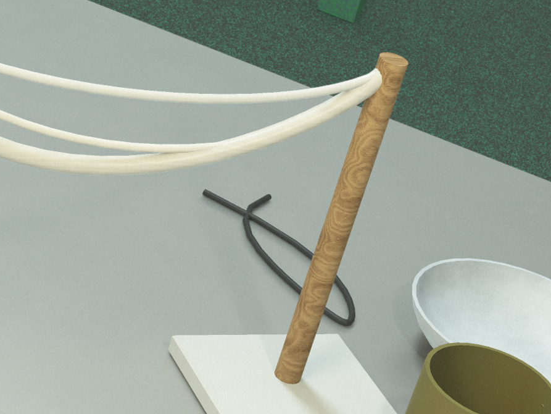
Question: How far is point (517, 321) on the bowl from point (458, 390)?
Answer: about 0.214 metres

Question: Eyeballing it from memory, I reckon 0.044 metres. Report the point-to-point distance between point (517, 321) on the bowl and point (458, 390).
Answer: about 0.214 metres

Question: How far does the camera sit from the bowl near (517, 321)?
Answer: about 1.334 metres

